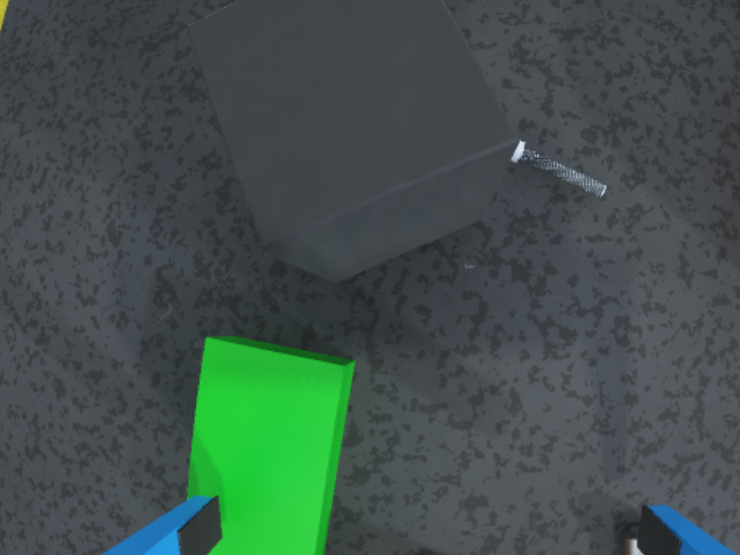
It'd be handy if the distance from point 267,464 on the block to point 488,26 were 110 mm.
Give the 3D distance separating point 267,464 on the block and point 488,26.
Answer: 139 mm.
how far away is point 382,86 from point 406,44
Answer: 9 mm.
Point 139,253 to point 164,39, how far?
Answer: 73 mm.
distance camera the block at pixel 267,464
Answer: 124 mm.
